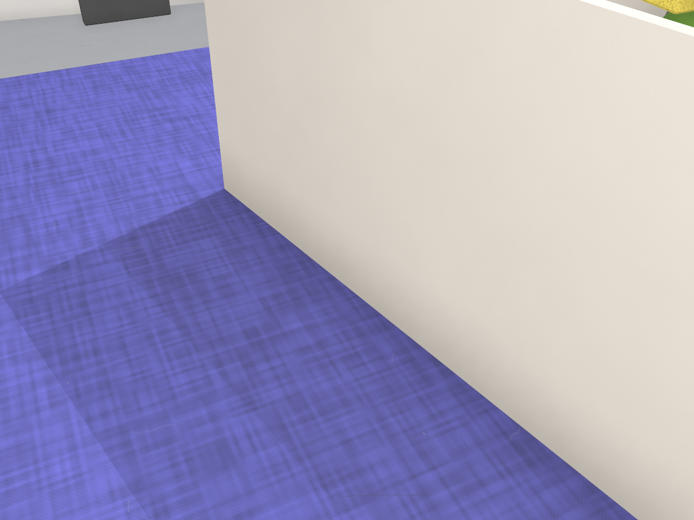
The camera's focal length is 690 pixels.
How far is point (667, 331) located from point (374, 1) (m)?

about 0.154 m

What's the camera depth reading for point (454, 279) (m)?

about 0.282 m

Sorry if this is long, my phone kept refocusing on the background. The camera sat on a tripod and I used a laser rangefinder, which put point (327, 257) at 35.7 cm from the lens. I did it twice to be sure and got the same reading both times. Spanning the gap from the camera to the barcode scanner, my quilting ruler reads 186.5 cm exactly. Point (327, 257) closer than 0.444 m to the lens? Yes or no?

yes

